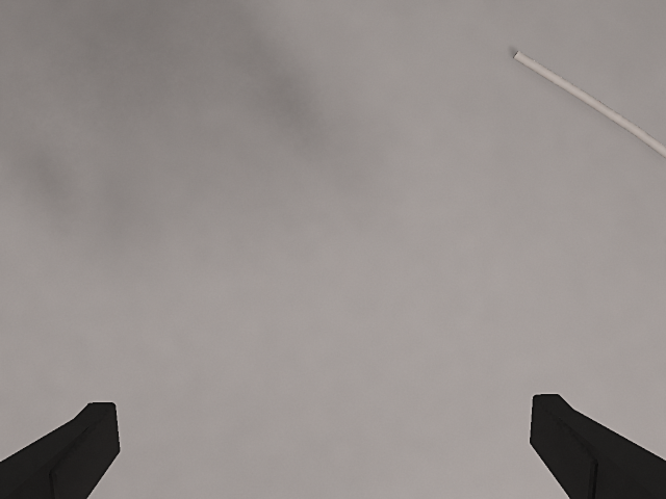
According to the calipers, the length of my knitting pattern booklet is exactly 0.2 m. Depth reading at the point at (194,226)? 0.198 m.
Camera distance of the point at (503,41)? 0.303 m.
